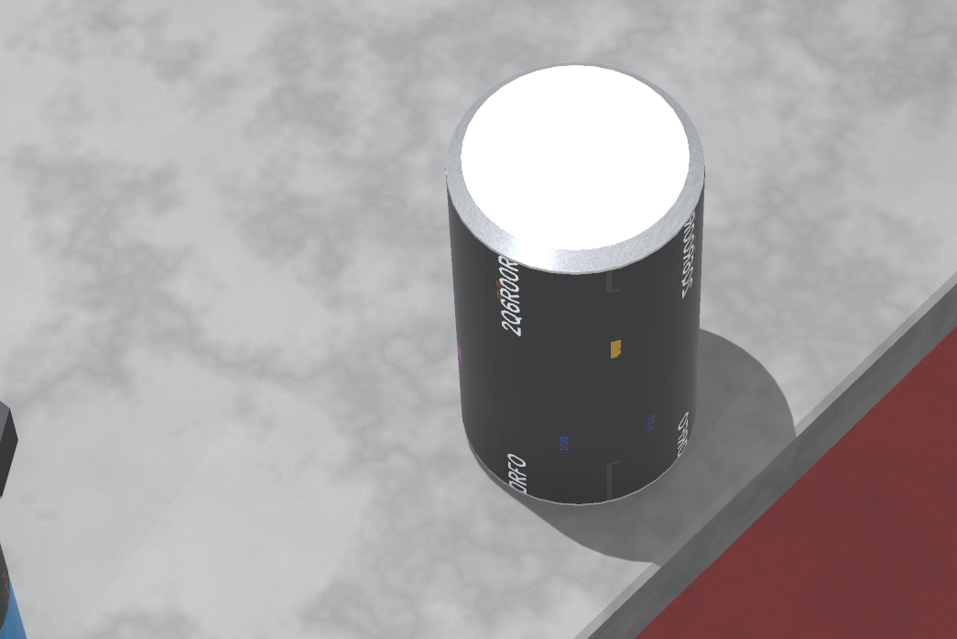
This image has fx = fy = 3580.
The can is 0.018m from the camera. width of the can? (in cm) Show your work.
0.018m can't be right, so I'll go by the picture.
Depth ≈ 93.1 cm
Endpoints: (453, 284), (700, 284)
Size in the image = 700 − 453 = 247 px
Real size = depth × size in the image ÷ focal length = 93.1 × 247 ÷ 3580 = 6.4 cm
